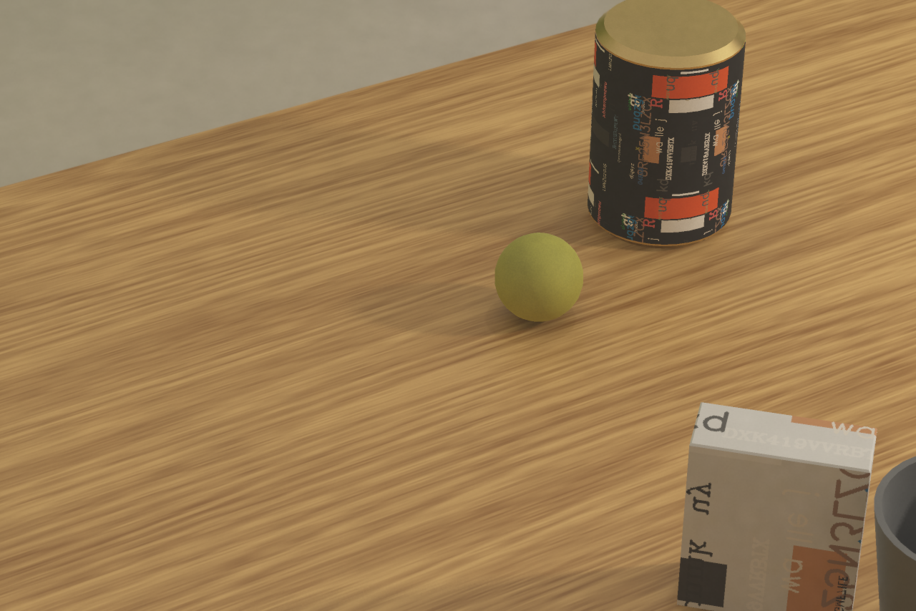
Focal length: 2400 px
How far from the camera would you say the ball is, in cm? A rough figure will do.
Approximately 113 cm.
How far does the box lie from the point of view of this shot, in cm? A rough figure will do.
Estimated at 95 cm.
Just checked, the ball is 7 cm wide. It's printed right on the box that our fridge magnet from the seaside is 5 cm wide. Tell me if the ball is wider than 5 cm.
Yes
